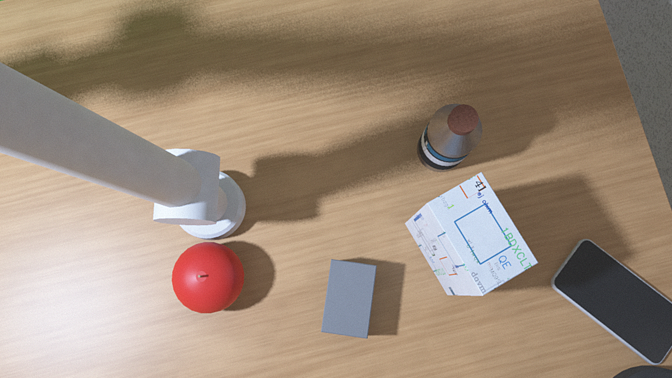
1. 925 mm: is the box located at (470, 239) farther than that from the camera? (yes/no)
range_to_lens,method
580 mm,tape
no
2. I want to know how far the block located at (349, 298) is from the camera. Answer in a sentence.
The depth is 690 mm.
